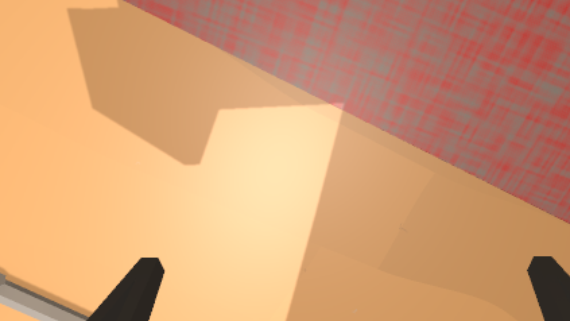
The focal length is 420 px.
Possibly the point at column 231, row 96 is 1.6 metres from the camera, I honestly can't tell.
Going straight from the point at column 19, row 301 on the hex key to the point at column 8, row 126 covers 0.07 metres.
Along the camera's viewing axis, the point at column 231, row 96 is 0.14 metres out.
